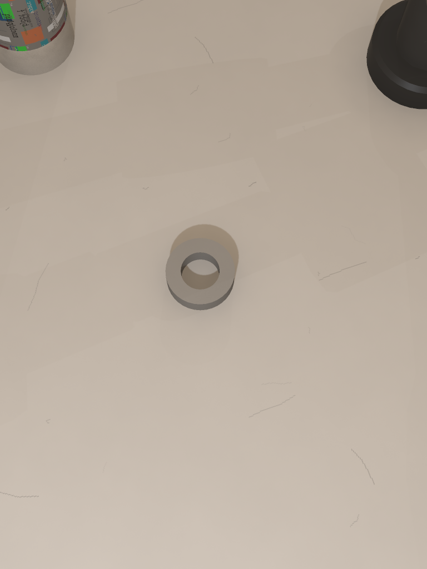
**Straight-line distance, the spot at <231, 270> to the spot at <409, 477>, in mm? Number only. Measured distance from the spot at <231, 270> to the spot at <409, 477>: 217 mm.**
217

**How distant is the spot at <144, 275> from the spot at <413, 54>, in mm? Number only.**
295

